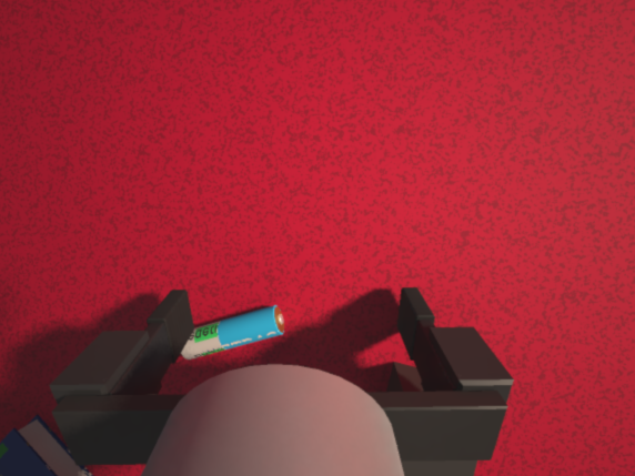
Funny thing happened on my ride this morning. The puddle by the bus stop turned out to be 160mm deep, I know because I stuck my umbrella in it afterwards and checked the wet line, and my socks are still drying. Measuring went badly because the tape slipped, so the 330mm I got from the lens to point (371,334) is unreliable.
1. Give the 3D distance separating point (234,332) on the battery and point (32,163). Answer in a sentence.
The Euclidean distance from point (234,332) on the battery to point (32,163) measures 149mm.
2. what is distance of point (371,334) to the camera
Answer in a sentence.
The depth of point (371,334) is 151mm.
